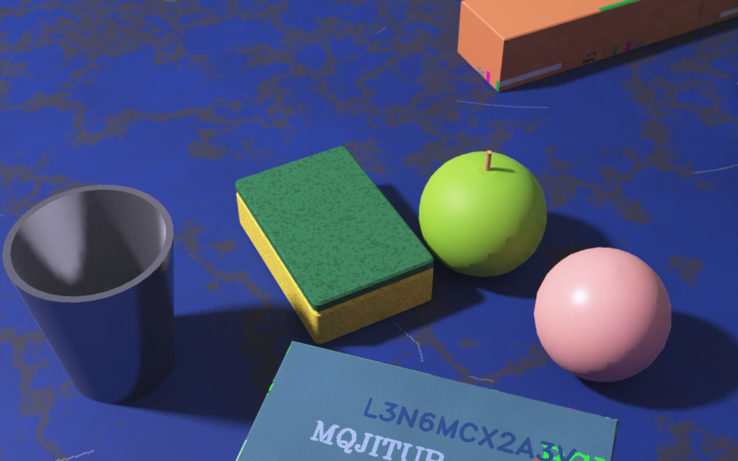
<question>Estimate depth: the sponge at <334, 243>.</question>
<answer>45.2 centimeters</answer>
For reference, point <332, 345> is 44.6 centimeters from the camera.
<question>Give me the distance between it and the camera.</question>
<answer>44.6 centimeters</answer>
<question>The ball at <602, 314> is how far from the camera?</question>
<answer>39.4 centimeters</answer>
